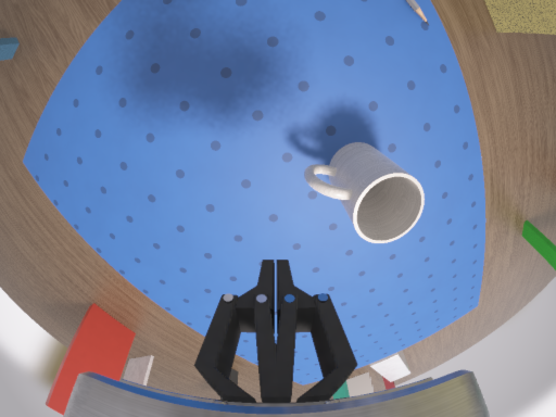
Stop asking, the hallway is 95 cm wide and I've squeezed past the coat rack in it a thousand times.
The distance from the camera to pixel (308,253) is 32.3 cm.
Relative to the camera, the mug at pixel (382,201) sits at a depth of 24.4 cm.
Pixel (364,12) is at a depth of 17.3 cm.
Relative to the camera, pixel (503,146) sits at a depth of 93 cm.
